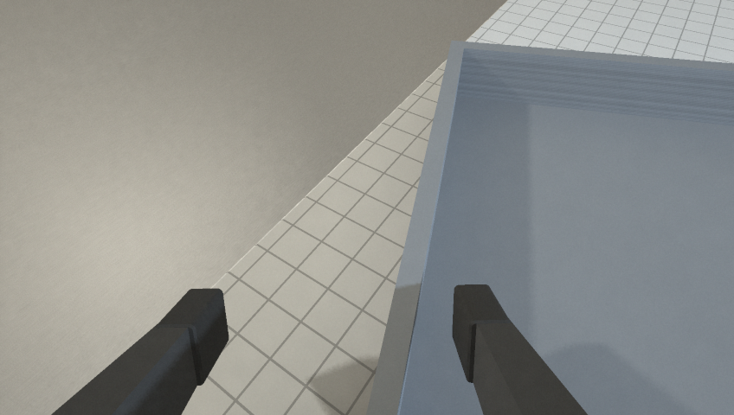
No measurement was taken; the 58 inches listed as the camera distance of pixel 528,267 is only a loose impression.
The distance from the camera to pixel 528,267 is 5.5 inches.
